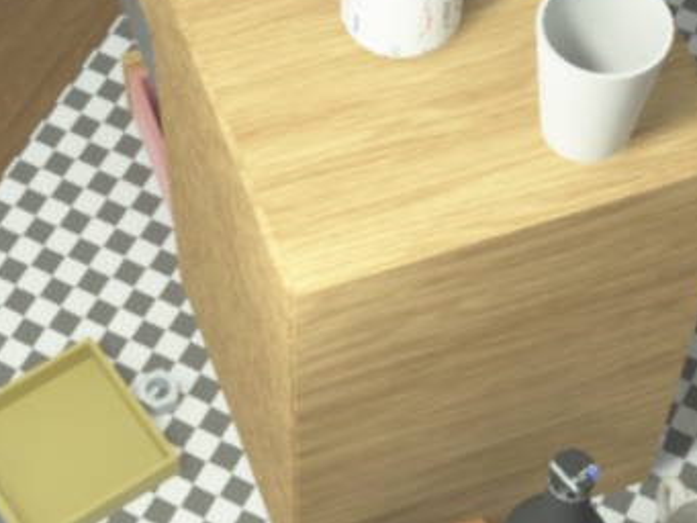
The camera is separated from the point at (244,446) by 163 cm.
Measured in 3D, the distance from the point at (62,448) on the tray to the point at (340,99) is 50 cm.
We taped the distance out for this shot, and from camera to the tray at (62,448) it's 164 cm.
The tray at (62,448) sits 164 cm from the camera.
